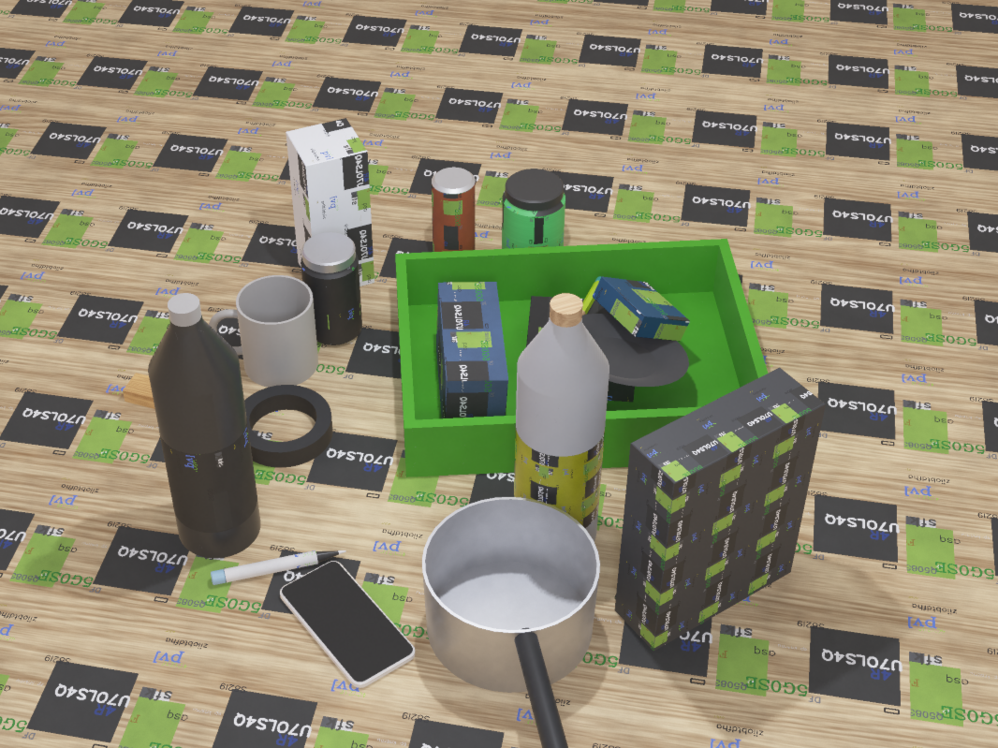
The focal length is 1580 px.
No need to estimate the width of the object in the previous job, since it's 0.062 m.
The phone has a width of 0.07 m.
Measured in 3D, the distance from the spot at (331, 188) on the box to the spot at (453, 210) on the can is 0.15 m.
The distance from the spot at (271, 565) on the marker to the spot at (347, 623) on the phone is 0.11 m.
